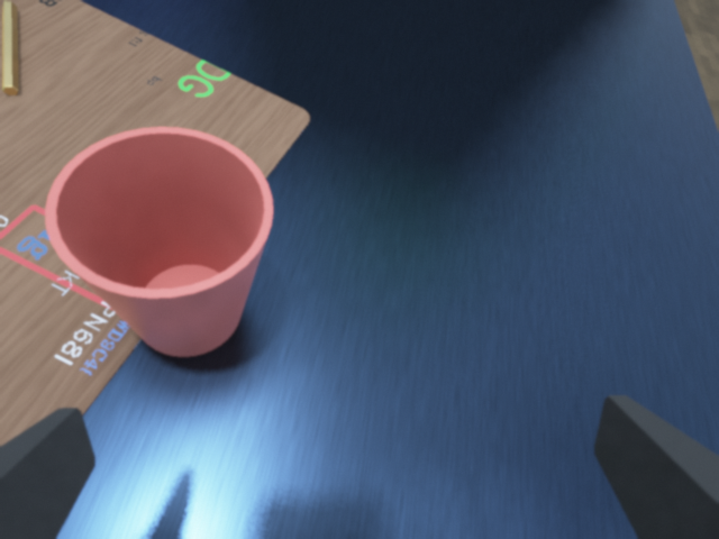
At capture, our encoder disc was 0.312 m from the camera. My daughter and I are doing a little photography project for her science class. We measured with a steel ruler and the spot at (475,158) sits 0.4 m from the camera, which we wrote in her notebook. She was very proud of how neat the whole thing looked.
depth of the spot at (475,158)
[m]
0.4

